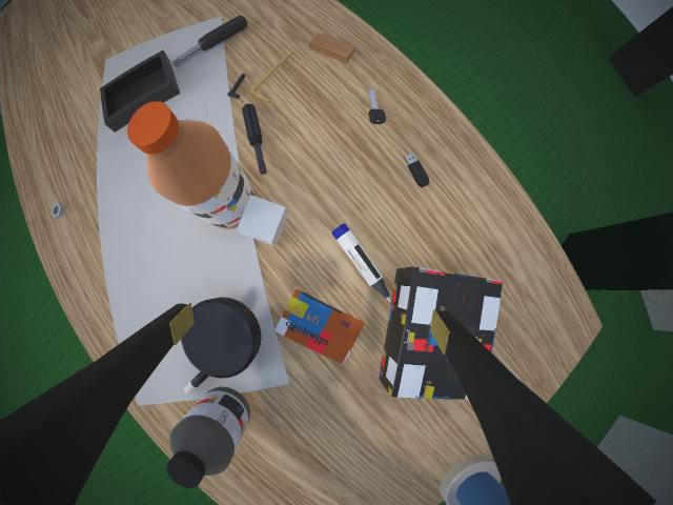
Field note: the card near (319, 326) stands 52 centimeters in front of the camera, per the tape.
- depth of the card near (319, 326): 52 centimeters.
